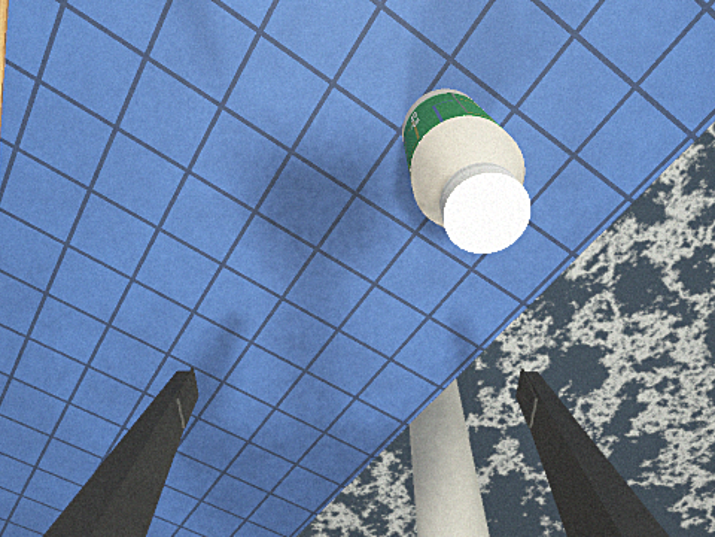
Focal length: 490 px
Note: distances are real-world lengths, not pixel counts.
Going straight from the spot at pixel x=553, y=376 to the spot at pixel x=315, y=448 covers 93.2 centimetres.
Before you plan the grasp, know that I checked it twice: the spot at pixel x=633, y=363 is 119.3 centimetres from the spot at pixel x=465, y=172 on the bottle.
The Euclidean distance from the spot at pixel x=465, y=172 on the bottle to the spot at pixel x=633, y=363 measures 119.3 centimetres.
